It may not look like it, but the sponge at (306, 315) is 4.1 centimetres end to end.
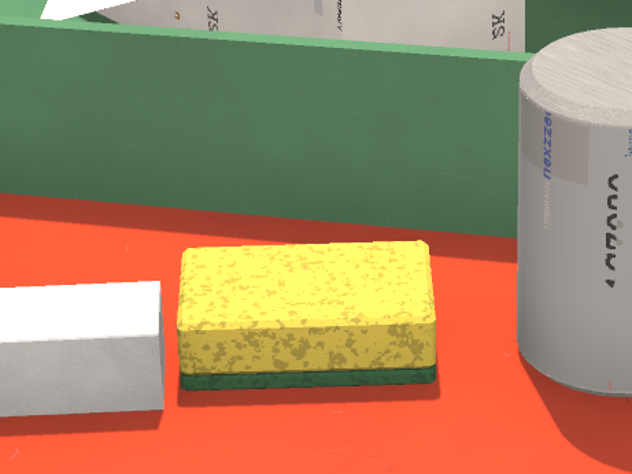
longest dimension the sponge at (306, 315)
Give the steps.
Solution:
Physical size = 4.1 cm (as stated)
No estimate is needed, so the answer is 4.1 cm.
